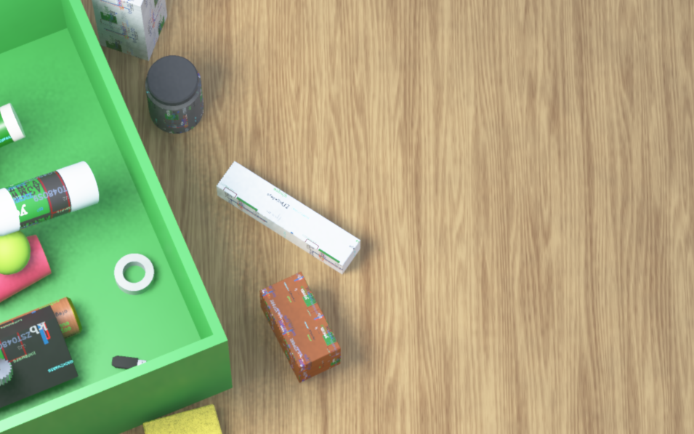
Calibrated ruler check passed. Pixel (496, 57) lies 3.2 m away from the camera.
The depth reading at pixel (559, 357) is 3.08 m.
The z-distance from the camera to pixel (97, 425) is 2.98 m.
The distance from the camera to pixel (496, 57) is 3.2 m.
